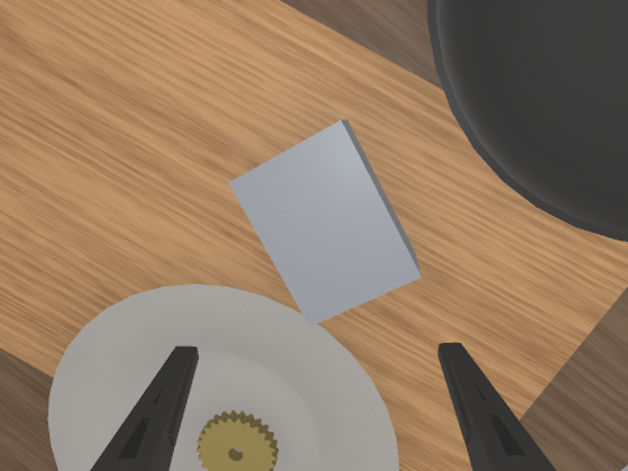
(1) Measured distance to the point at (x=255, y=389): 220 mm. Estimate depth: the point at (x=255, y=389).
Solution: 220 mm
